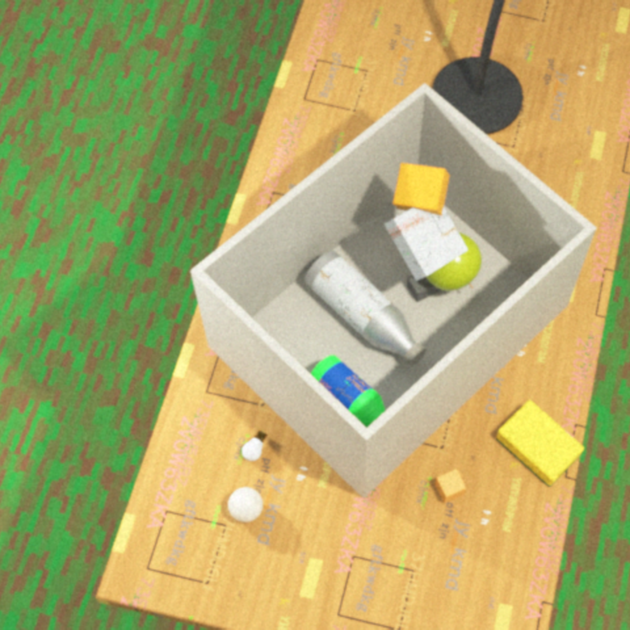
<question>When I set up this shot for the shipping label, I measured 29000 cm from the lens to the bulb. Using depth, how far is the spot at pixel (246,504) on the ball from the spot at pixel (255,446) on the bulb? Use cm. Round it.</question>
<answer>~9 cm</answer>
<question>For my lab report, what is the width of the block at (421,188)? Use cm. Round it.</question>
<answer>~6 cm</answer>
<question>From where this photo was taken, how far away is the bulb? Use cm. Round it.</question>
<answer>29000 cm can't be right. It looks like about 160 cm.</answer>
